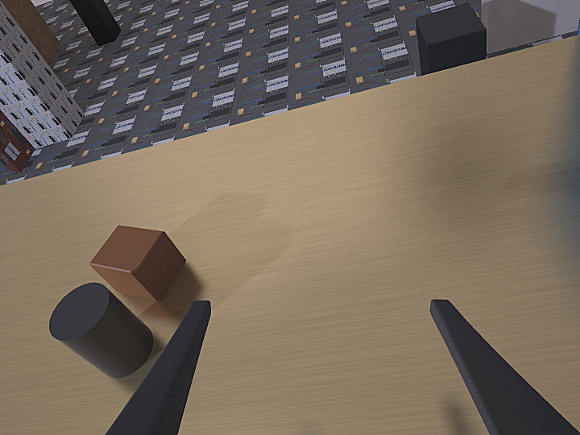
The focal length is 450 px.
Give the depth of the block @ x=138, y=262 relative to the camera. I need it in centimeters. 23.9 cm
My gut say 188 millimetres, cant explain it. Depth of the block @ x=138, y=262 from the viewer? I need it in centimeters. 23.9 cm
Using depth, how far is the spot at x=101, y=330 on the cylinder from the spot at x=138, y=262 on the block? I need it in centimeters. 4.4 cm
